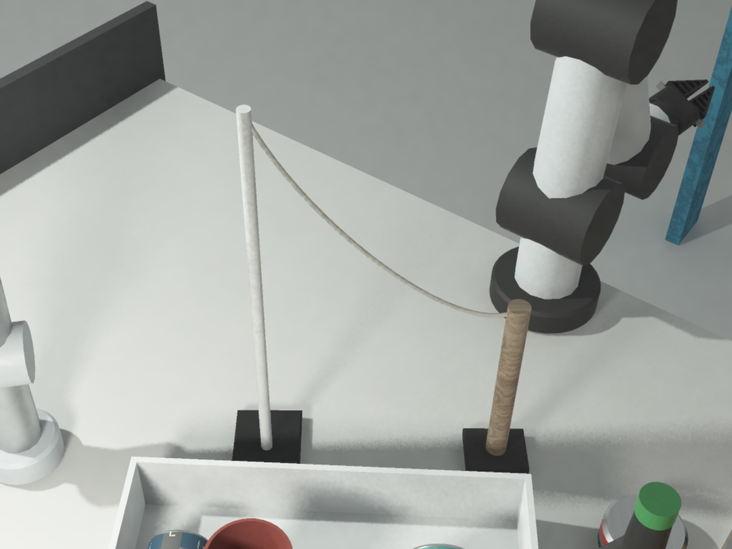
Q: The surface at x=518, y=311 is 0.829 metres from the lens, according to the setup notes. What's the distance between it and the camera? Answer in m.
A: 0.829 metres
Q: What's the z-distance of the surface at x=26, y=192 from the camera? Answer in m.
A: 1.236 metres
